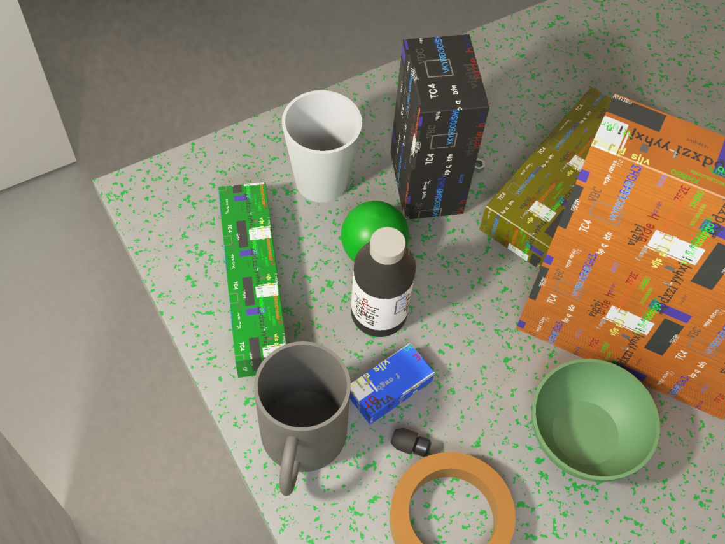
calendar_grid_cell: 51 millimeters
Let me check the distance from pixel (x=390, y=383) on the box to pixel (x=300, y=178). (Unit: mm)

232 millimeters

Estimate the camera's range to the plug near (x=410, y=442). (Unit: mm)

831 millimeters

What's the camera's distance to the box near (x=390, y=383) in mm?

855 millimeters

